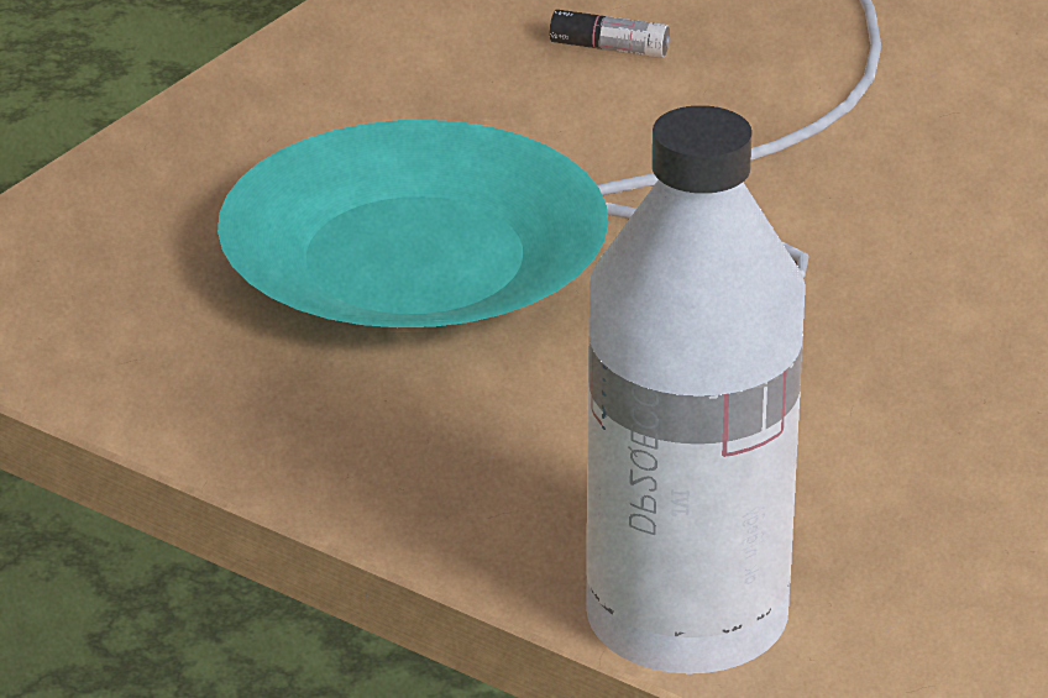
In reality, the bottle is 0.065 m wide.
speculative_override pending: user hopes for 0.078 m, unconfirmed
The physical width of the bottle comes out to 0.065 m.
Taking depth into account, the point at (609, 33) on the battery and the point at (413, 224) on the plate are 0.162 m apart.
